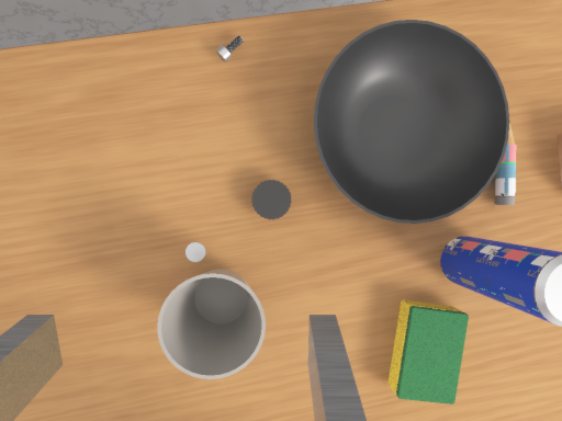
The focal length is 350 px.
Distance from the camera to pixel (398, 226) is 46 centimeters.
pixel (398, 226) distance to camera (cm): 46
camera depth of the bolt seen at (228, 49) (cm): 42
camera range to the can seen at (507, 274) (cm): 34
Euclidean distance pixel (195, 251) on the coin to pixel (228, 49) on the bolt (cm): 25
